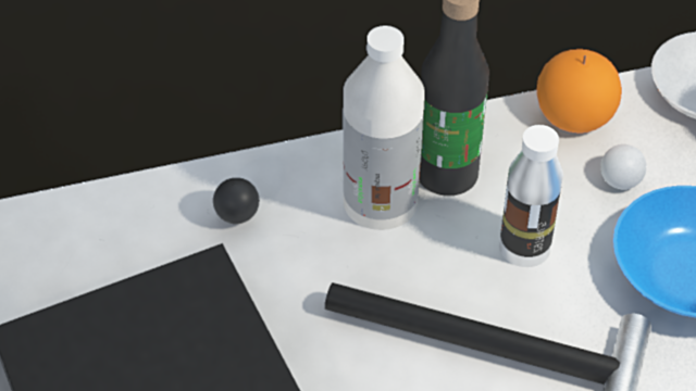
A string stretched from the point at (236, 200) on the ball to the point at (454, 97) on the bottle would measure 0.22 meters.
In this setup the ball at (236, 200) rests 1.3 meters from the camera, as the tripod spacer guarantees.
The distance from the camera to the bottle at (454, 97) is 1.25 meters.
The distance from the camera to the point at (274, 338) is 1.25 meters.
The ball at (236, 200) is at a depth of 1.3 meters.
